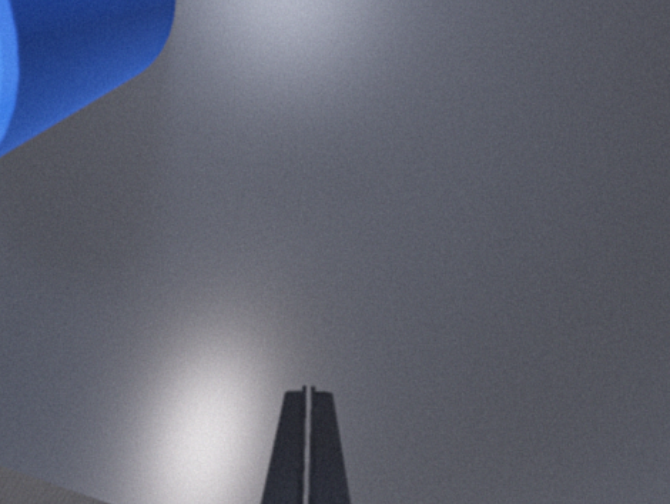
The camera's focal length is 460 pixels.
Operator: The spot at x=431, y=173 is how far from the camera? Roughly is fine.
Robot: 0.13 metres
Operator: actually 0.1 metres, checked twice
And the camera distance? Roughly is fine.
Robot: 0.1 metres
